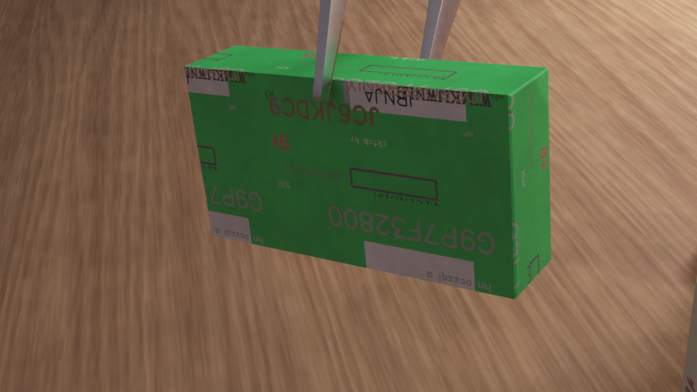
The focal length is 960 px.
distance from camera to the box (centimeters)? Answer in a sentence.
The camera is separated from the box by 41.8 centimetres.
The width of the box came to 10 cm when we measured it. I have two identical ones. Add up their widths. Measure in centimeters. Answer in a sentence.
It works out to 20 centimetres.
